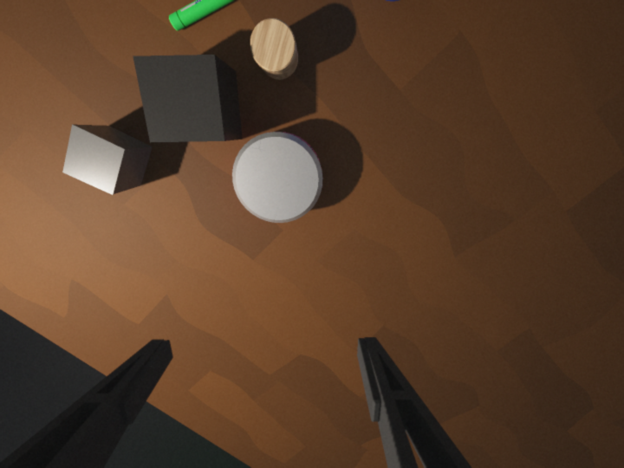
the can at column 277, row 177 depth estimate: 10 in
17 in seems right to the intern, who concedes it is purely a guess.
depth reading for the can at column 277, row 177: 10 in
